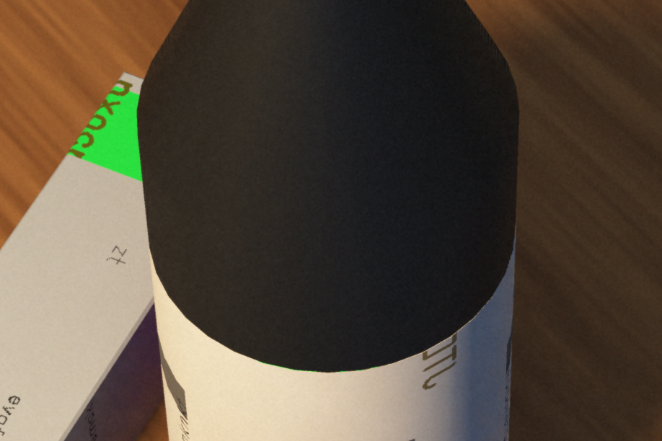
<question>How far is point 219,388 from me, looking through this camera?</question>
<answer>27 inches</answer>
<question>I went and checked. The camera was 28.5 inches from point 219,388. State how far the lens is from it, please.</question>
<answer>28.5 inches</answer>
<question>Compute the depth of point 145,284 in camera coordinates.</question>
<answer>34.1 inches</answer>
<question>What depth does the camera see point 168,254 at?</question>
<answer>27.7 inches</answer>
